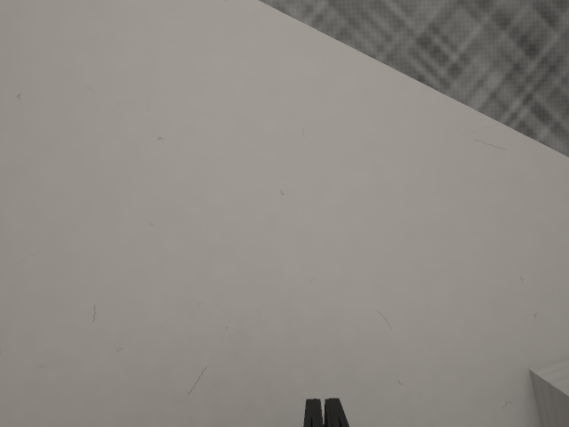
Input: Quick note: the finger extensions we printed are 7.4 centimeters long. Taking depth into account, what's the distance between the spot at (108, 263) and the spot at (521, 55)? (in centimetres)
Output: It comes to 14.1 centimeters.
